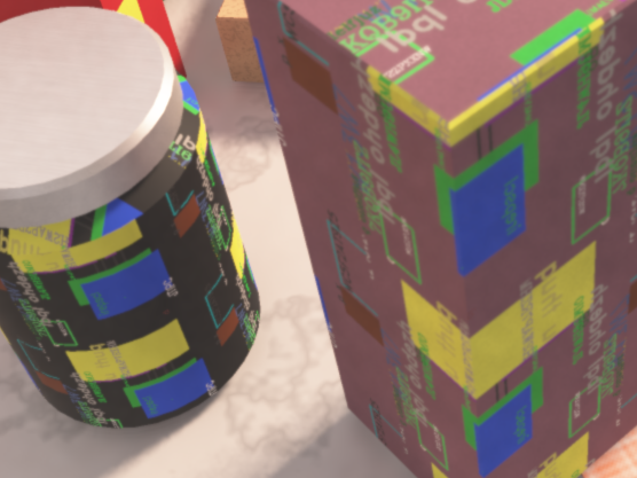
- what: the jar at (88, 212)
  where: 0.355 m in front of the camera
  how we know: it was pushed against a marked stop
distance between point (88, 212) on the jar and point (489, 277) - 0.133 m.
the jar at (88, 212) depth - 0.355 m.
